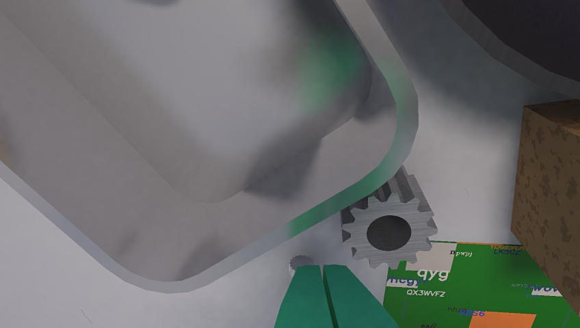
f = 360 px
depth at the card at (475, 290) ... 5.3 in
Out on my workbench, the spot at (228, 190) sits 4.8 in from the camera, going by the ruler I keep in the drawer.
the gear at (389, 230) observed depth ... 4.4 in
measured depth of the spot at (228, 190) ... 4.8 in
